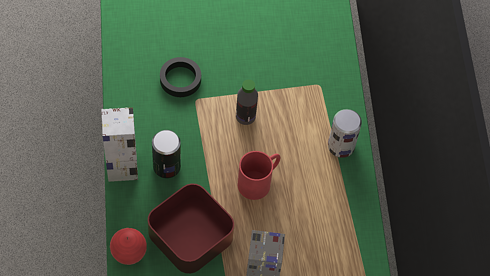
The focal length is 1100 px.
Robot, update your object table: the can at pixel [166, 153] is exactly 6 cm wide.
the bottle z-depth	242 cm
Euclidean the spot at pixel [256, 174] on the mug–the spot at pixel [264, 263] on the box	33 cm
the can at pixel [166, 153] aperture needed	6 cm
